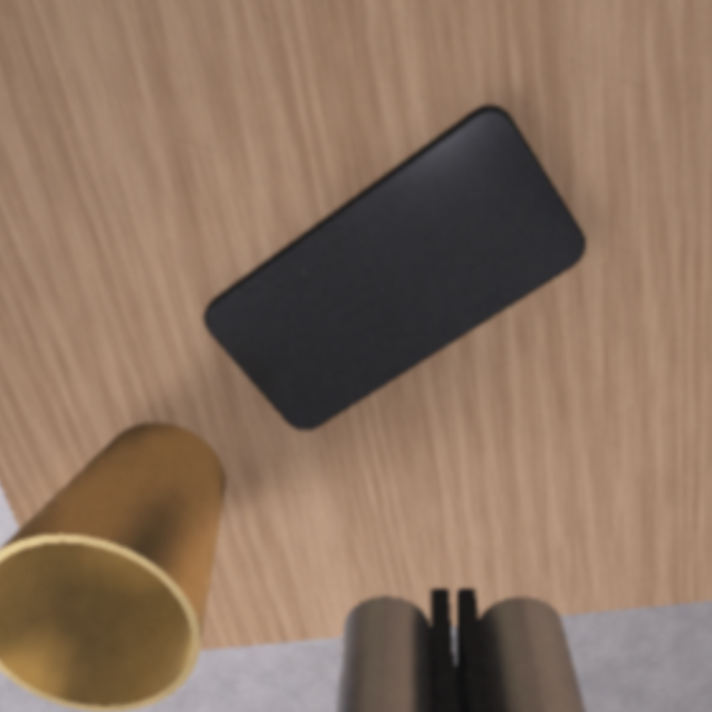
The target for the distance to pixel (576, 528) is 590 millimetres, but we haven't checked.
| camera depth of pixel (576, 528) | 369 millimetres. |
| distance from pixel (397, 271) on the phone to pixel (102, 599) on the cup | 183 millimetres. |
